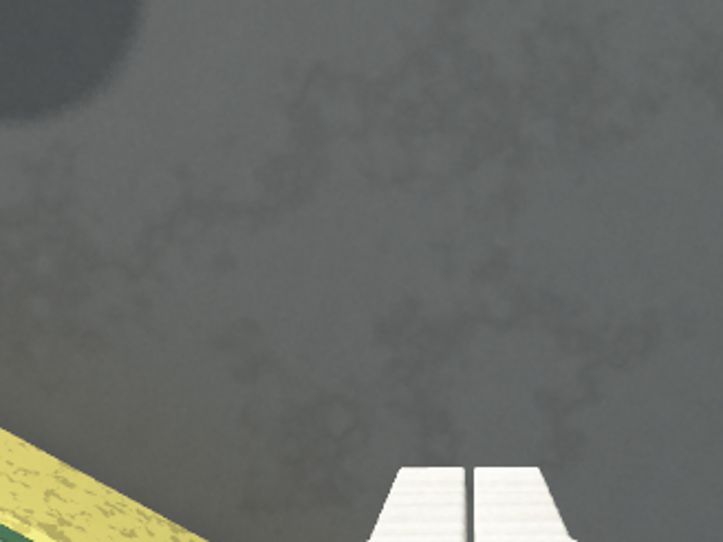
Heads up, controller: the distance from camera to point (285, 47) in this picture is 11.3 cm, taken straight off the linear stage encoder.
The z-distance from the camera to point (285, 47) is 11.3 cm.
